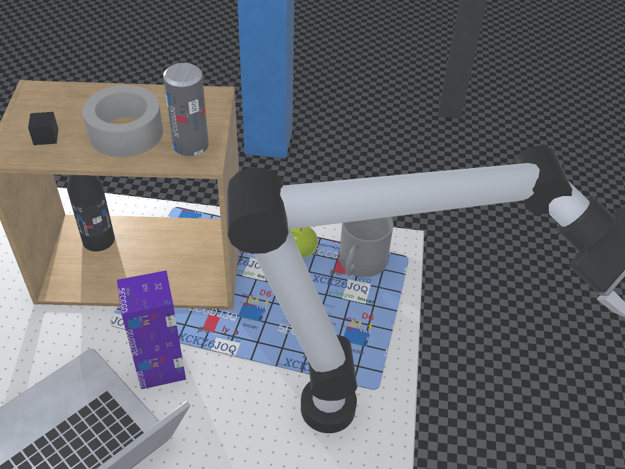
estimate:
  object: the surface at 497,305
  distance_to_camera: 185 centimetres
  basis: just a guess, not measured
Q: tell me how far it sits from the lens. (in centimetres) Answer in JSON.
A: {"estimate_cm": 234}
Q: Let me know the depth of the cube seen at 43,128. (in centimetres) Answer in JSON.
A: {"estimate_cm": 110}
